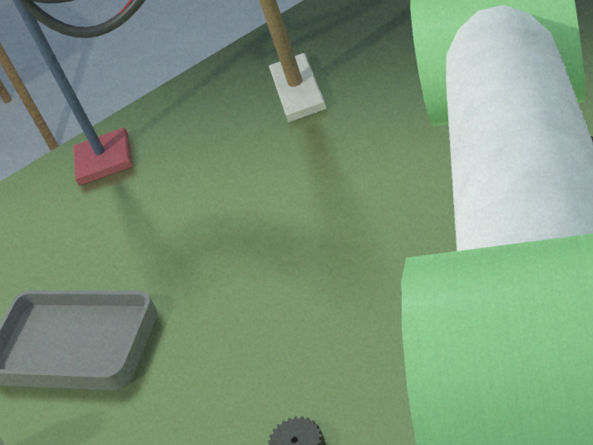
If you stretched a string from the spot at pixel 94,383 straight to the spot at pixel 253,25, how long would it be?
Around 225 cm.
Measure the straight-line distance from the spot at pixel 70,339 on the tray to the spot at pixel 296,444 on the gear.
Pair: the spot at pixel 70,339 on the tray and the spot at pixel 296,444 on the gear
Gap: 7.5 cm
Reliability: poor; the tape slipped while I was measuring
Roughly 31.8 cm in a straight line.
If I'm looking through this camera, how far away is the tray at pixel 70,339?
It's roughly 109.2 cm from the lens.
